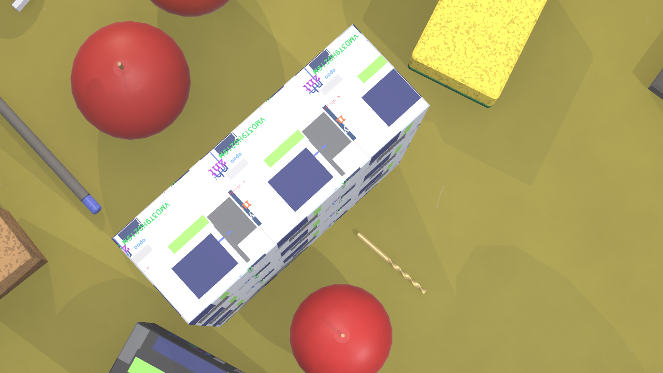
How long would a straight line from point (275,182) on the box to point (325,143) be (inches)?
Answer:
1.3
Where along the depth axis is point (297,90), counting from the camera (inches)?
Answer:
23.2
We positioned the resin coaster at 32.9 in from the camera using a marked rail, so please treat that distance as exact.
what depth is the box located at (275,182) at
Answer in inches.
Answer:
22.9
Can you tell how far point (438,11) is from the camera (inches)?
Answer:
30.6
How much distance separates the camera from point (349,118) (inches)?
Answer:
23.1
